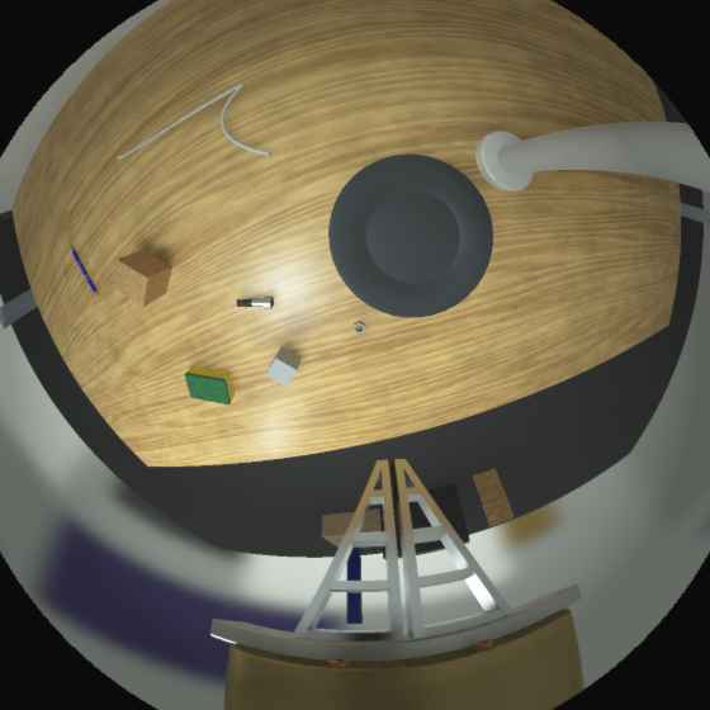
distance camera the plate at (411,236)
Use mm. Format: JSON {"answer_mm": 301}
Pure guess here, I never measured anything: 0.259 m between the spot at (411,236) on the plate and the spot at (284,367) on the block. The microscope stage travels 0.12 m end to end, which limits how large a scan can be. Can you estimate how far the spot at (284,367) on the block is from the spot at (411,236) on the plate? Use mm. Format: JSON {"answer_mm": 257}
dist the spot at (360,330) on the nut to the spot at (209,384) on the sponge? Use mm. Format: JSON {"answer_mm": 278}
